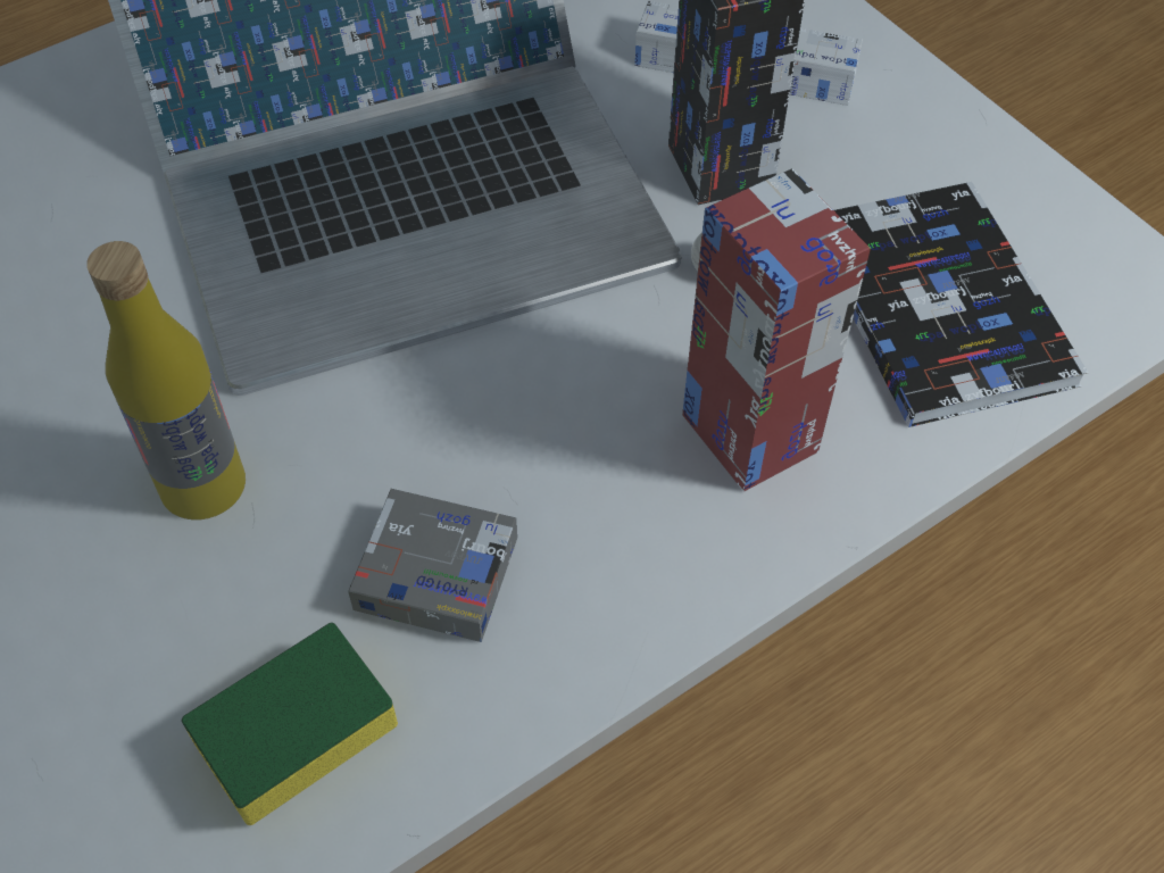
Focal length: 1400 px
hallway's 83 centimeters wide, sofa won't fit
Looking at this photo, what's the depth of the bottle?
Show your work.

Real size ~ 5.7 cm
Opposite edges: (116, 398), (205, 360)
Apparent size = sqrt((205 - 116)**2 + (398 - 360)**2) = 97 px
Depth = focal length * real size / apparent size = 1400 * 5.7 / 97 = 82.3 cm
